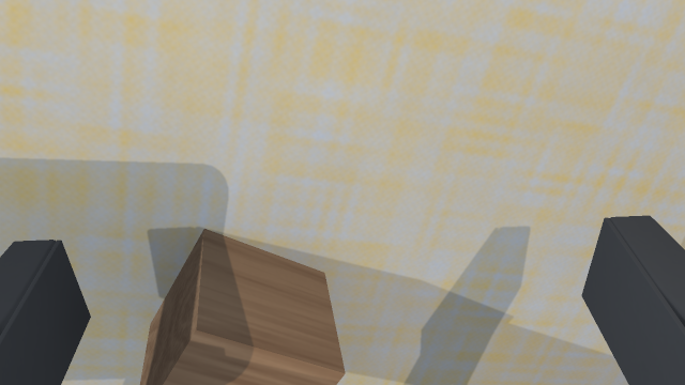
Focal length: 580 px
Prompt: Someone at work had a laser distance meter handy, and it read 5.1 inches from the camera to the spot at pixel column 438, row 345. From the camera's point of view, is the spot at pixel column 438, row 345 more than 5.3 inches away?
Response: no

